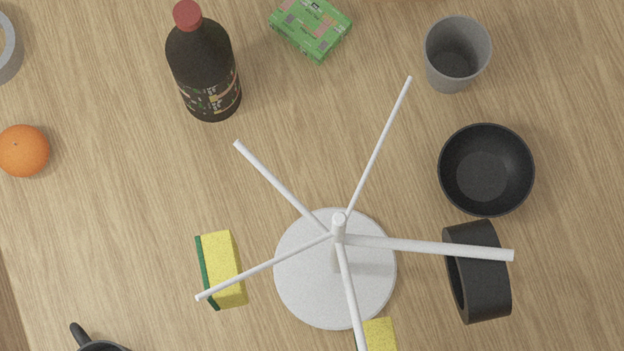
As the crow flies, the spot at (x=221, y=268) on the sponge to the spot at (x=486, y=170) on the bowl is 477 mm.
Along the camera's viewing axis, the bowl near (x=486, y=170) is 1483 mm out.
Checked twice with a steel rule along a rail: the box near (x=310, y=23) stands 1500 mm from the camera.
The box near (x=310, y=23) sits 1500 mm from the camera.
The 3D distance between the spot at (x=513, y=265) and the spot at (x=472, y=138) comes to 169 mm.
